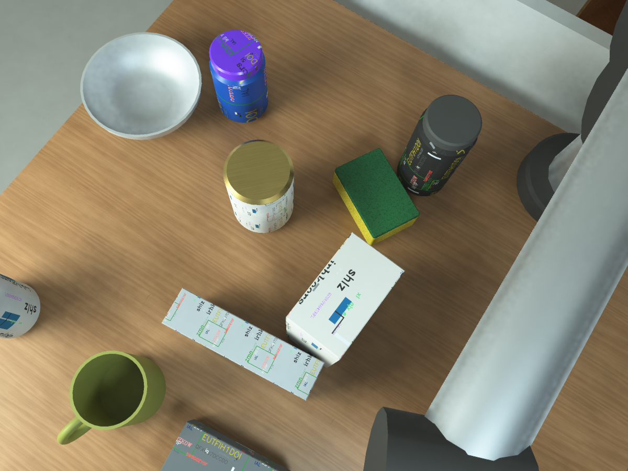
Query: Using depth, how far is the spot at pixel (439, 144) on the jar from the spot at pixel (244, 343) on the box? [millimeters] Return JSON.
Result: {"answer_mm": 281}
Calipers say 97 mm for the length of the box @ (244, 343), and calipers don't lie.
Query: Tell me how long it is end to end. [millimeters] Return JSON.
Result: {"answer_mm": 97}
